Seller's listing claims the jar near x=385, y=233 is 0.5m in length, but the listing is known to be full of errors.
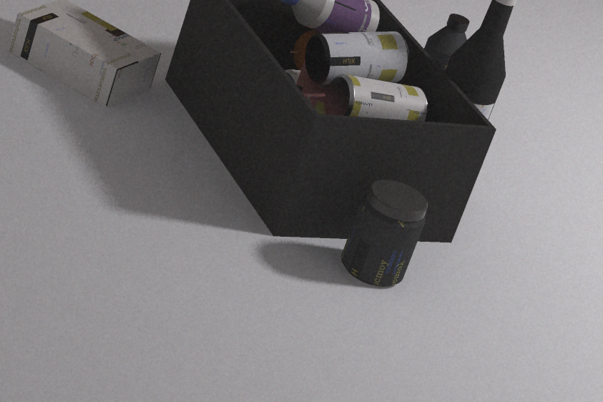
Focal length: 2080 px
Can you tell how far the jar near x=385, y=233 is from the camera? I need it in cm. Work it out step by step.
True span ≈ 12.7 cm
Opposite edges: (366, 283), (403, 184)
Span in the image = √((403 - 366)² + (283 - 184)²) = 106 px
Distance from the camera = focal length · true span / span in the image = 2080 · 12.7 / 106 = 249.2 cm
